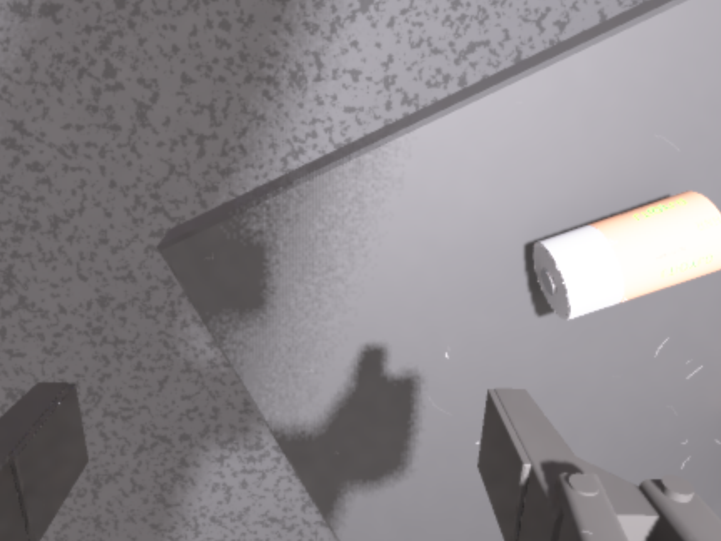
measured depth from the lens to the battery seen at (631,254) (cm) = 21
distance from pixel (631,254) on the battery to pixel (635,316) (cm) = 5.8
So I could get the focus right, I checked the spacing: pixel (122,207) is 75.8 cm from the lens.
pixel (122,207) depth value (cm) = 75.8
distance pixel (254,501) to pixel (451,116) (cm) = 91.4
